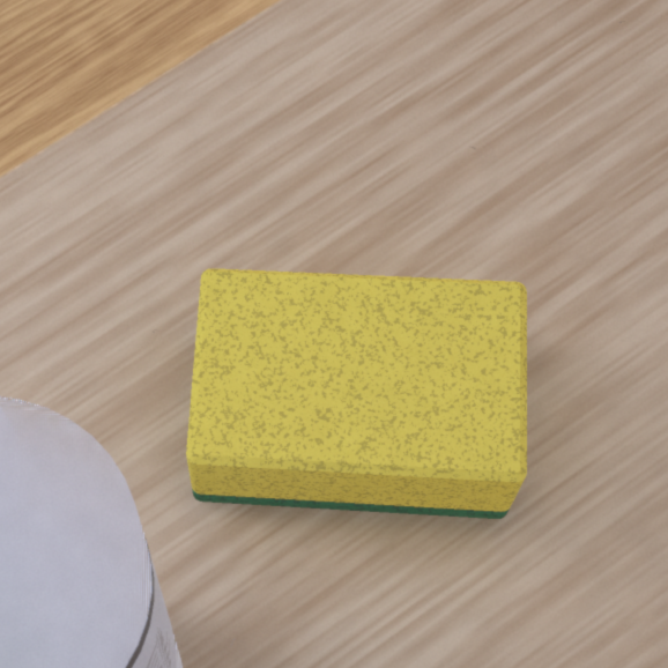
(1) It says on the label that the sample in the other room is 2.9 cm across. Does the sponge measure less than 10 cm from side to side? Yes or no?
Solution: yes
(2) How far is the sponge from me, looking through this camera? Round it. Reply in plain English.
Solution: I'd say 38 cm.
